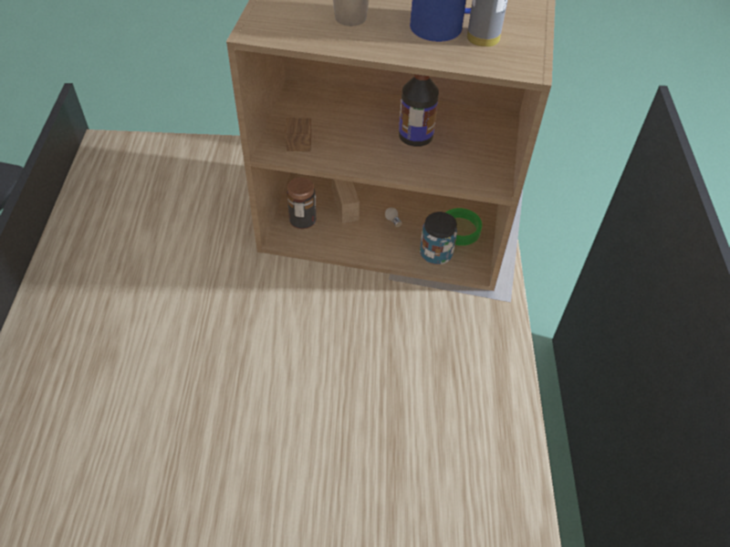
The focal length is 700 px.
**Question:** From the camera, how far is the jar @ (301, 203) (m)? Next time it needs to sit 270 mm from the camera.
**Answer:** about 1.52 metres

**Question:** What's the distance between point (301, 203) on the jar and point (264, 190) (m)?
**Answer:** about 0.09 metres

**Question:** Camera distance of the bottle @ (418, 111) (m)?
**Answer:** about 1.32 metres

